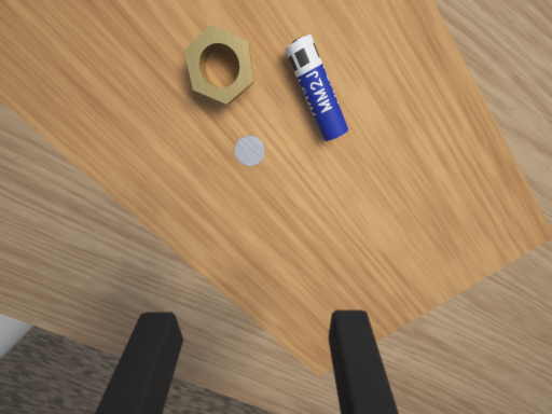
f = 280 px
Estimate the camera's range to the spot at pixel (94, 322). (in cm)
Roughly 26.9 centimetres
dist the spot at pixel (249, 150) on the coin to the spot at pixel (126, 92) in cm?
Roughly 9.3 centimetres
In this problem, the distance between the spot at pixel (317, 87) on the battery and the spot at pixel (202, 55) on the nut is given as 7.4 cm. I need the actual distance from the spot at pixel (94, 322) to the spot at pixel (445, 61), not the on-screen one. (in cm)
Roughly 36.7 centimetres
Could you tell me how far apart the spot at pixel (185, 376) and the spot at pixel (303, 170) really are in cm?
Roughly 25.3 centimetres
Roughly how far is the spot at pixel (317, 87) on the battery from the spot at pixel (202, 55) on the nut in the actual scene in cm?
7.4 centimetres
